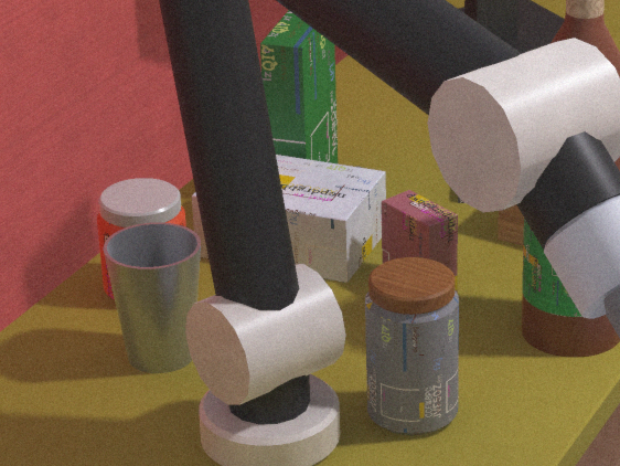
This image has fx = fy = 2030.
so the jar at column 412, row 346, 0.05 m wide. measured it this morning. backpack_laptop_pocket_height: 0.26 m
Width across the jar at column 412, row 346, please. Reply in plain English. The answer is 0.05 m.
